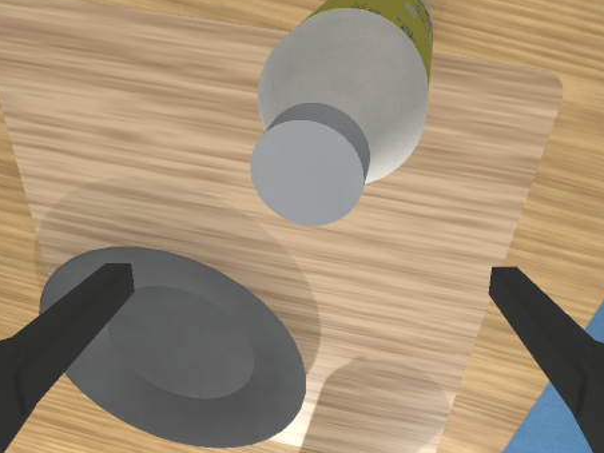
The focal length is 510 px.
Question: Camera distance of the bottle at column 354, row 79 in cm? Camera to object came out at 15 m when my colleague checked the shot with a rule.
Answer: 15 m can't be right. It looks like about 14.6 cm.

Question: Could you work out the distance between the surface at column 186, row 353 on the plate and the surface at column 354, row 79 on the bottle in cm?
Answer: 34.8 cm

